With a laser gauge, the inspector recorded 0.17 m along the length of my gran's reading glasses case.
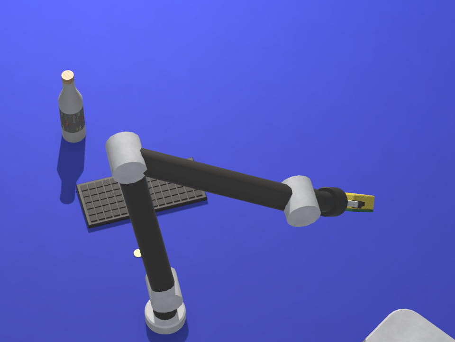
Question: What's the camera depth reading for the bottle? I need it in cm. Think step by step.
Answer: True size ≈ 5.8 cm
Opposite edges: (59, 107), (82, 105)
Apparent size = √((82 − 59)² + (107 − 105)²) = 23 px
Focal length ≈ 1760 px
Distance from the camera = focal length × true size ÷ apparent size = 1760 × 5.8 ÷ 23 = 443.8 cm
